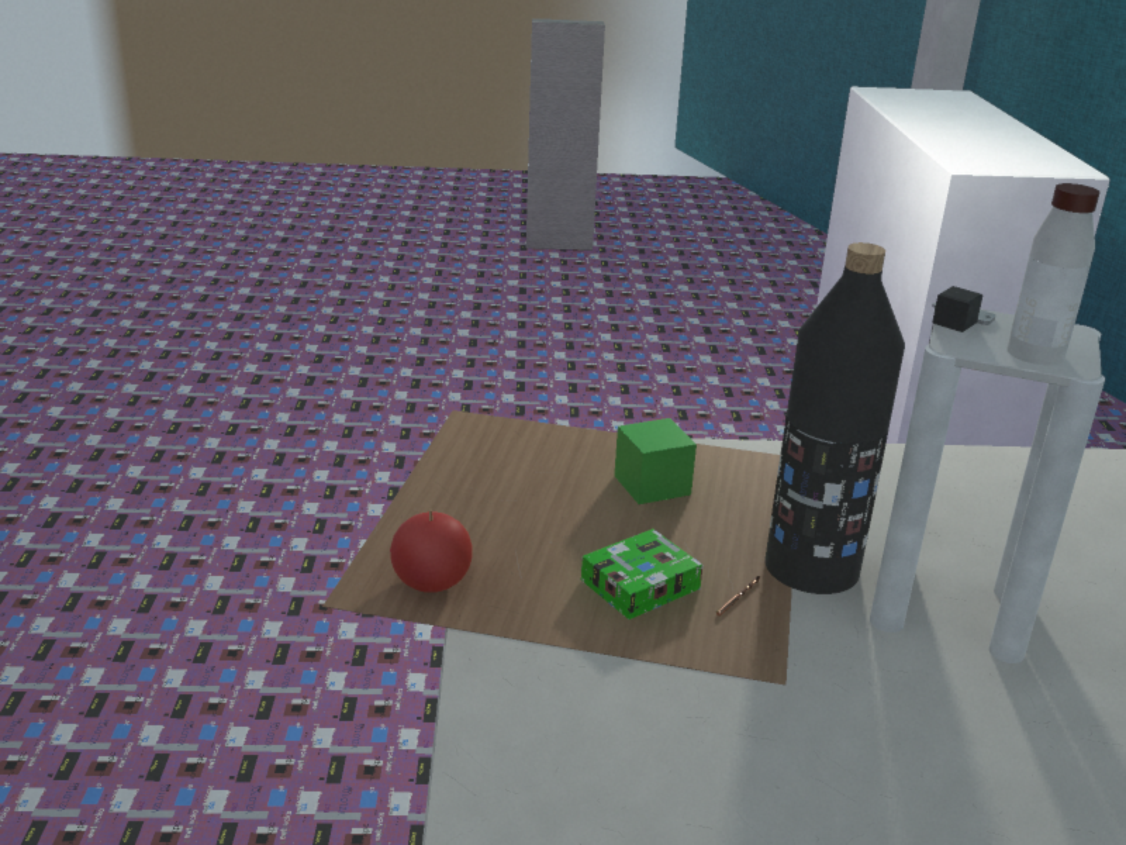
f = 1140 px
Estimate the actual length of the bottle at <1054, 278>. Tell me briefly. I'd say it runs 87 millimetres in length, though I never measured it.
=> Around 133 millimetres, longest side.
